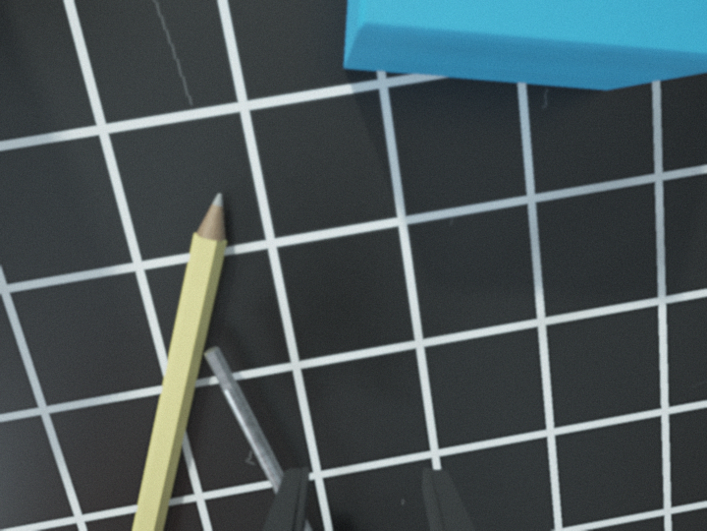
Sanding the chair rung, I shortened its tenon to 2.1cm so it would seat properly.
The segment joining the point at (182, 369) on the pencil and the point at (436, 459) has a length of 7.2cm.
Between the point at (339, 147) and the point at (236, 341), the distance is 5.5cm.
